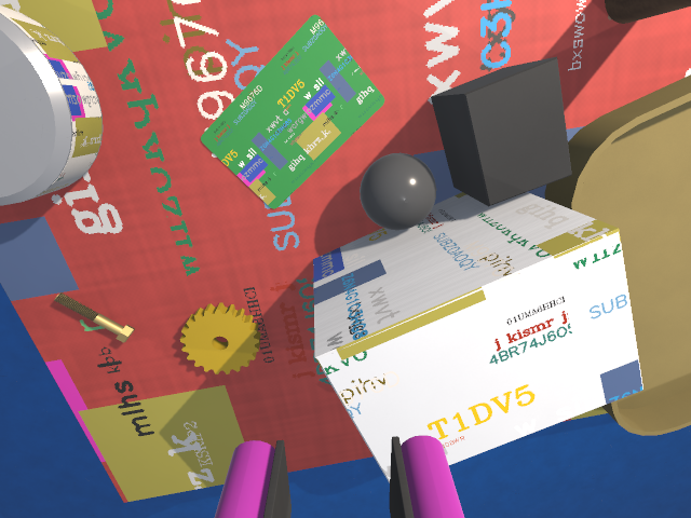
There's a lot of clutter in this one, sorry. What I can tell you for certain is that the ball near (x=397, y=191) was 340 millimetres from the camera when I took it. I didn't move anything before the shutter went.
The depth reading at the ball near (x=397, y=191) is 340 millimetres.
